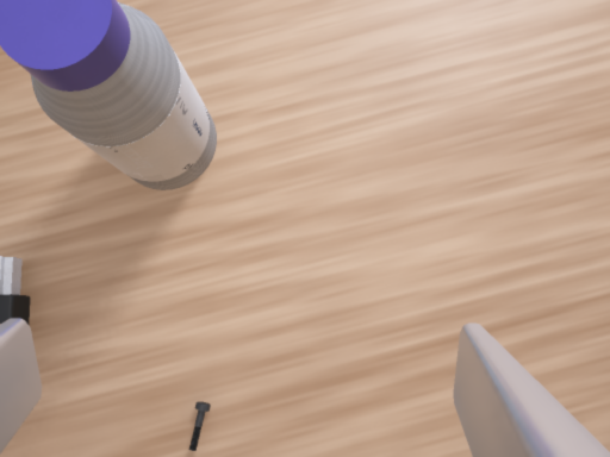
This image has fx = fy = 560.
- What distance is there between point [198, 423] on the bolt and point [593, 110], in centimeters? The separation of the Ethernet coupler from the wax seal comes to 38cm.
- The vector from point [198, 423] on the bolt to point [593, 110] has a length of 20.3cm.
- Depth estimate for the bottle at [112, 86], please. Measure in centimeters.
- The distance from the camera to the bottle at [112, 86] is 15.2cm.
